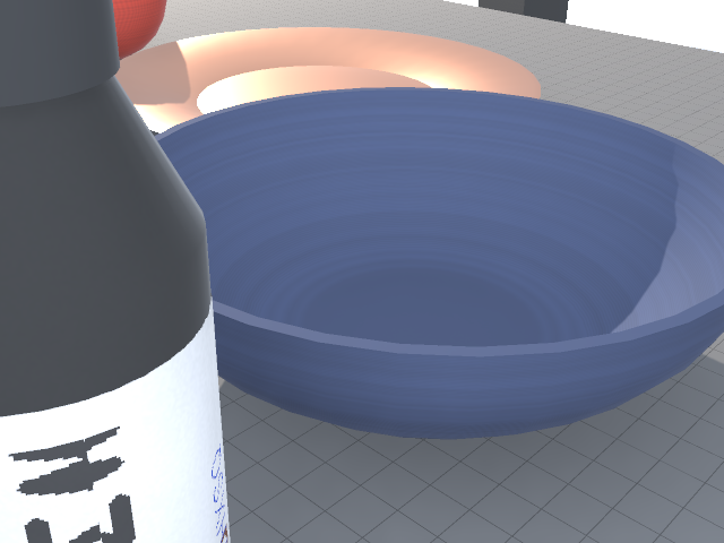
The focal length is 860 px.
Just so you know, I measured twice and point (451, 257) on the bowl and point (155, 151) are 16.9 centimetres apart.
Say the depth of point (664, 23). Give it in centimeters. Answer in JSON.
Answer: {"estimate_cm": 262.5}
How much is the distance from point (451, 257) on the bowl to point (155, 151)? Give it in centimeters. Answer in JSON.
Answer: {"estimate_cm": 16.9}
